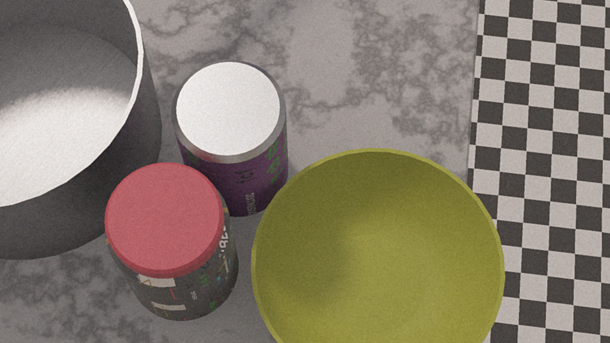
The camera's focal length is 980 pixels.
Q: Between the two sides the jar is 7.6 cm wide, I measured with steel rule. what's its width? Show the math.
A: True size: about 7.6 cm, as given
Answer: 7.6 cm
